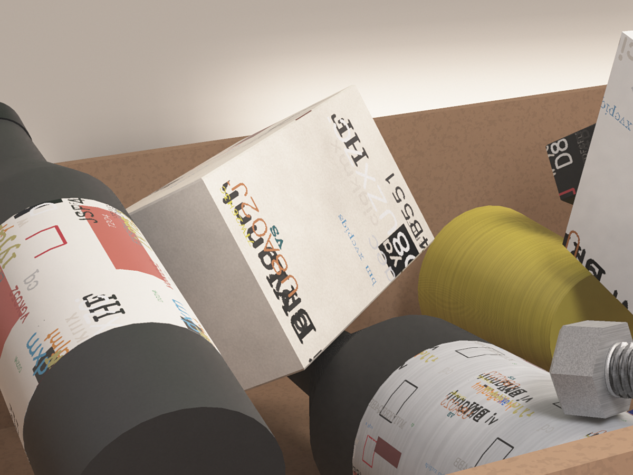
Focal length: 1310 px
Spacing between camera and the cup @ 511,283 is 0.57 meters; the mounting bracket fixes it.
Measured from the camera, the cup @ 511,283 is 0.57 meters away.
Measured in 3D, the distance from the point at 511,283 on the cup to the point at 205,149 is 0.15 meters.
